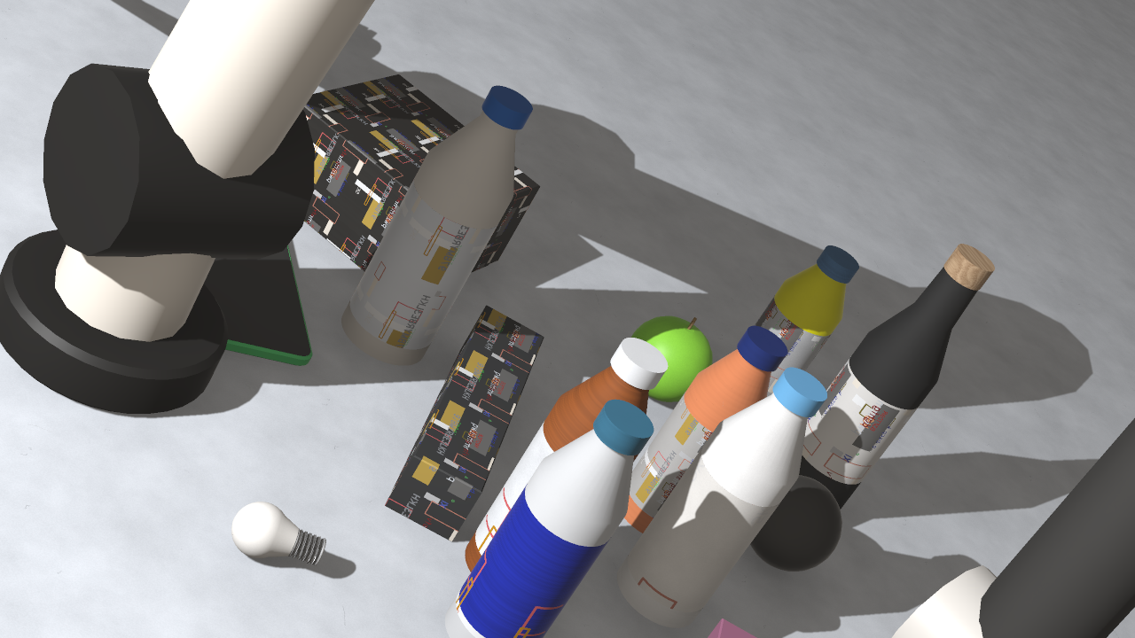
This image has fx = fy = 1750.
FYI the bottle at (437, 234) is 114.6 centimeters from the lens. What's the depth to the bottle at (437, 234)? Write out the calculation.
Distance = 114.6 cm (from the question)
There's nothing to calculate: the depth is 114.6 cm.
